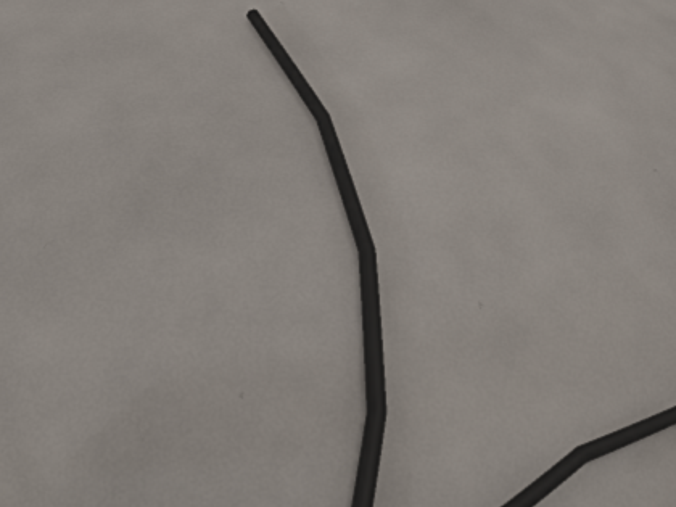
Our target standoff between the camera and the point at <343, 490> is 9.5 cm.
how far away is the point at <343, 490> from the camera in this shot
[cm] 11.5
